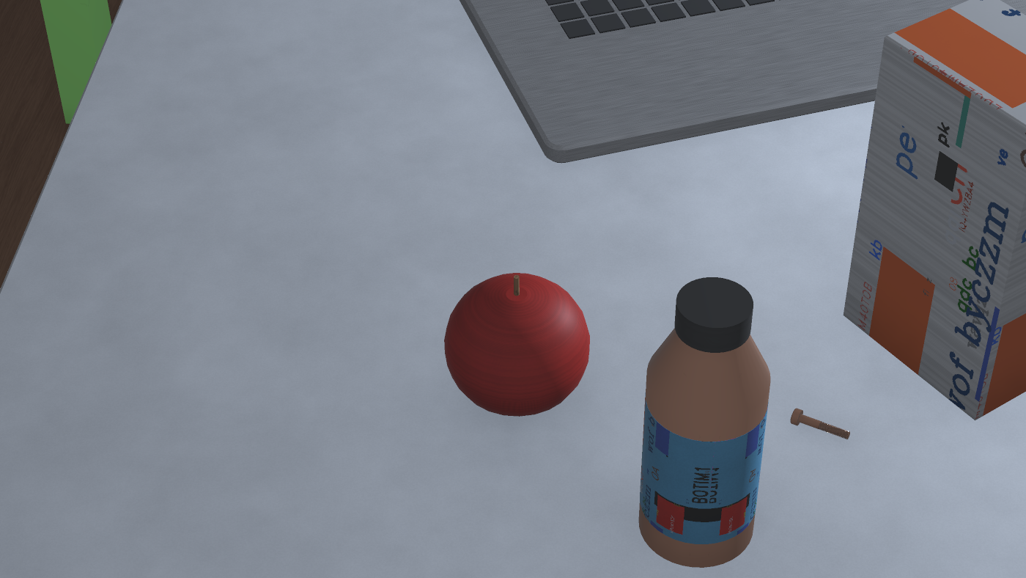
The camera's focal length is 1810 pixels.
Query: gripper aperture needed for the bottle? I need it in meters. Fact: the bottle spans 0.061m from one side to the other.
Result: 0.061m
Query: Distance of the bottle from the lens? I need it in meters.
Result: 0.901m
